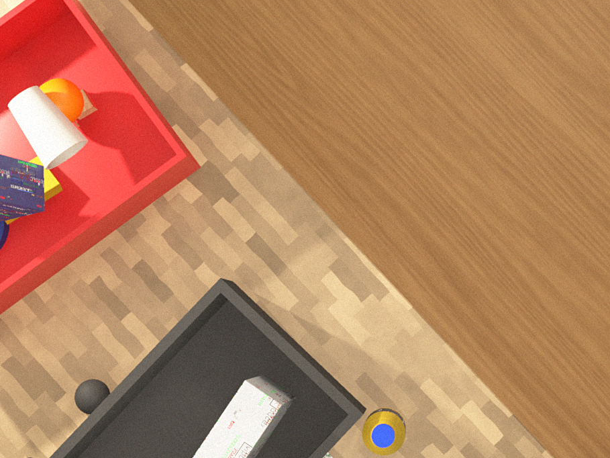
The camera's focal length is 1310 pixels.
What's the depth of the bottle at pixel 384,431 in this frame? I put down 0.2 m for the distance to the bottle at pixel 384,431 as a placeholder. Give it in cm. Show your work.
Physical span ≈ 5.7 cm
Edges: (362, 431), (405, 431)
Span in the image = 405 - 362 = 43 px
Distance = focal length · physical span / span in the image = 1310 · 5.7 / 43 = 173.7 cm
